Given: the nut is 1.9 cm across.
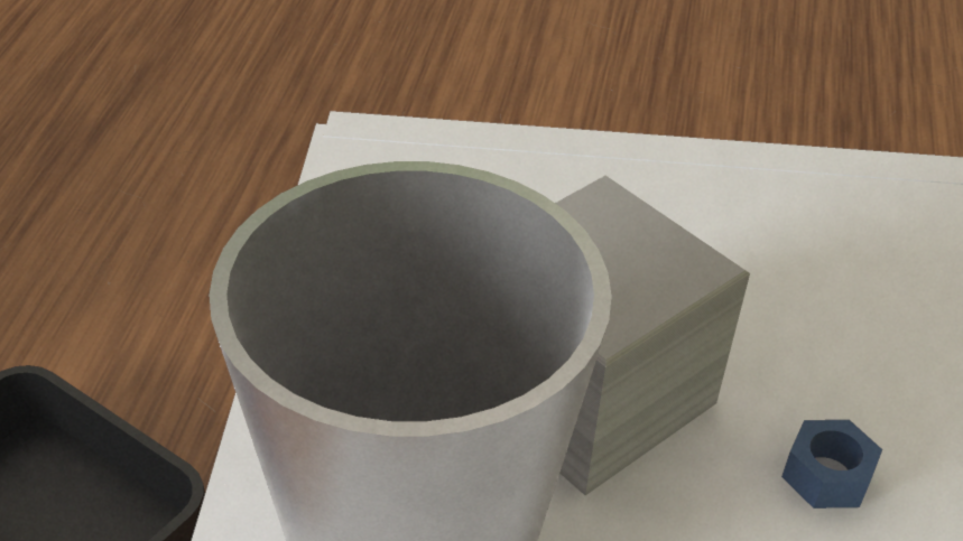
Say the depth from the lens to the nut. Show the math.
Physical size: about 1.9 cm (as stated)
Edges: (792, 448), (870, 479)
Size in the image = sqrt((870 - 792)^2 + (479 - 448)^2) = 84 px
Focal length: about 1260 px
Depth = focal length * physical size / size in the image = 1260 * 1.9 / 84 = 28.5 cm
